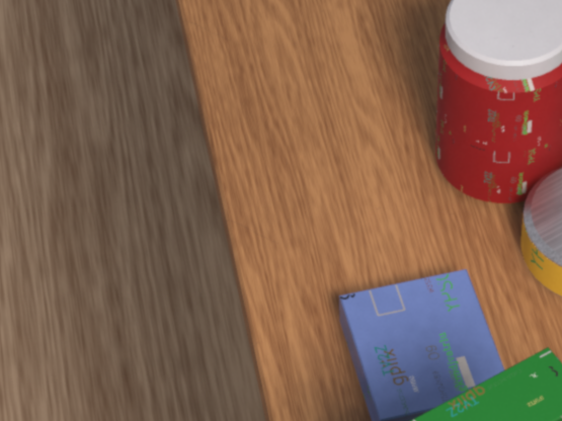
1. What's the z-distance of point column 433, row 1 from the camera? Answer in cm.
roughly 132.7 cm
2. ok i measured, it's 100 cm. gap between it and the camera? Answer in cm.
100 cm
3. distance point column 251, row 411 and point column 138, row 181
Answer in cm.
roughly 26.2 cm
